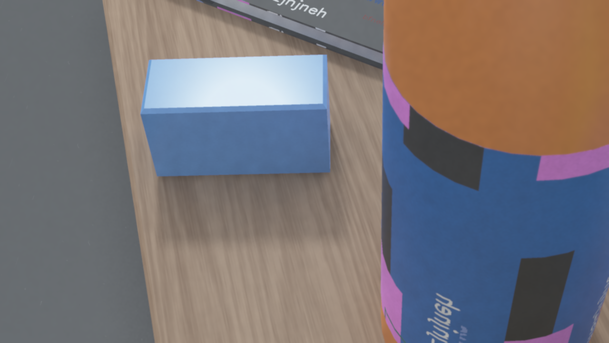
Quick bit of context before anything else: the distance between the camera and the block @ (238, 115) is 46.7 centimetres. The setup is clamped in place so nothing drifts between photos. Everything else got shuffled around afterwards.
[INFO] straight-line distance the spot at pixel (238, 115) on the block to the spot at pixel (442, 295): 15.3 centimetres.
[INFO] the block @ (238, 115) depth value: 46.7 centimetres.
